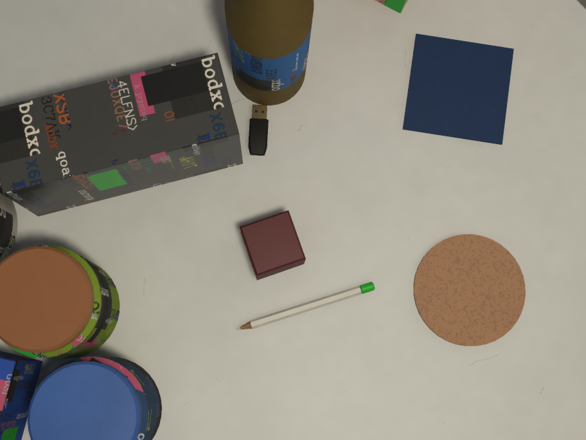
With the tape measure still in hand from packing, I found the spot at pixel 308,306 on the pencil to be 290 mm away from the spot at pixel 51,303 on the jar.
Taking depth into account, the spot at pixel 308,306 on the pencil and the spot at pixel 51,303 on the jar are 290 mm apart.
